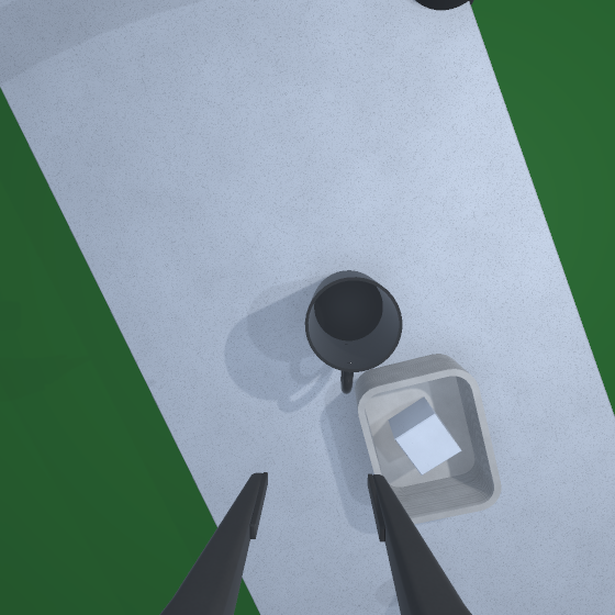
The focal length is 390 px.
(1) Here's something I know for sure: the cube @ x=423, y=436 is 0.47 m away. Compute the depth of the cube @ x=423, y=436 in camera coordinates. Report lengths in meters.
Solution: 0.47 m
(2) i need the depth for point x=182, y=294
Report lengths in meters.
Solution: 0.527 m
